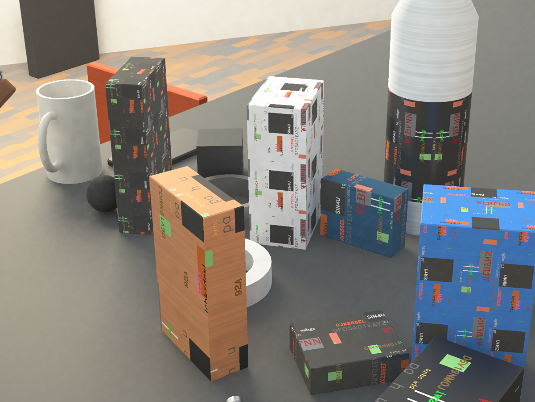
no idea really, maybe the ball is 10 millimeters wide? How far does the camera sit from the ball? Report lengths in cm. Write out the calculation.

Physical size ≈ 3.4 cm
Edge pixels: (86, 195), (115, 192)
Size in the image = √((115 − 86)² + (195 − 192)²) = 29 px
Focal length ≈ 940 px
Depth = focal length × physical size ÷ size in the image = 940 × 3.4 ÷ 29 = 110.2 cm
